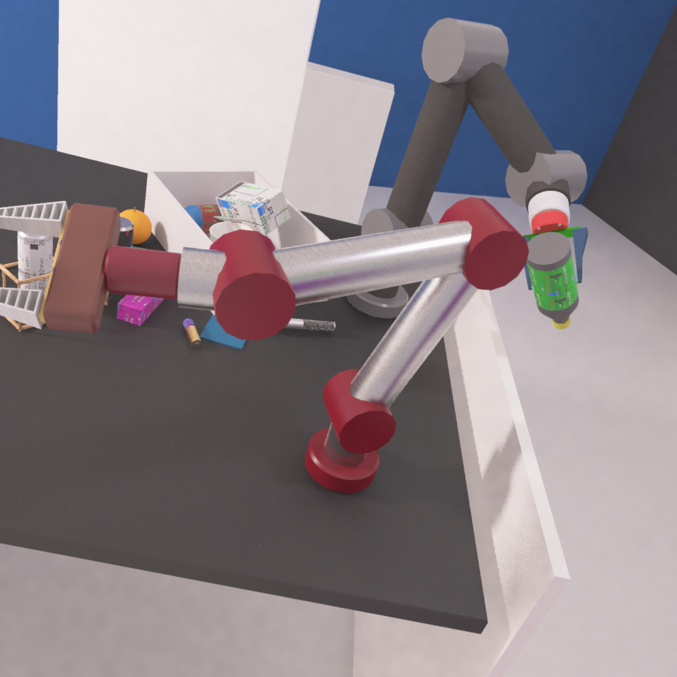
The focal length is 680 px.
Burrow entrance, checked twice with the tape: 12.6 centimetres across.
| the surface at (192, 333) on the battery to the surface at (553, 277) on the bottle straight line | 60.8 centimetres |
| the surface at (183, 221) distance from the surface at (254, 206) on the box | 14.3 centimetres |
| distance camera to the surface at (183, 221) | 133.9 centimetres |
